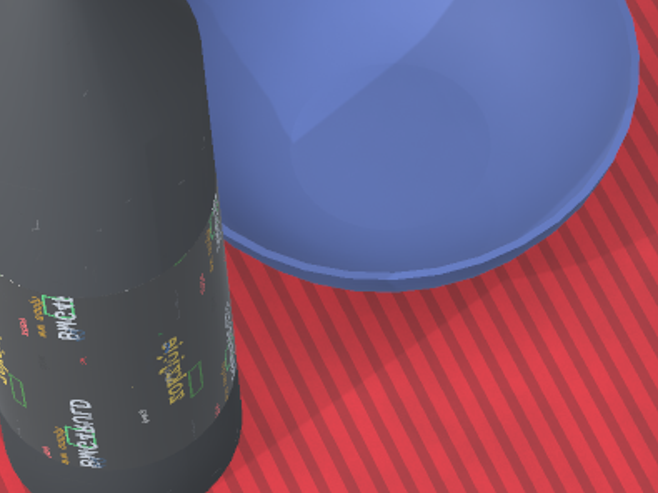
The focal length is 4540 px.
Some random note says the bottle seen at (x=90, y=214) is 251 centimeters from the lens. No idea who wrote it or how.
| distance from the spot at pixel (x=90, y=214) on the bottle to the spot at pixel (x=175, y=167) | 3 centimeters. |
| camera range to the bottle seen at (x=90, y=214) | 147 centimeters. |
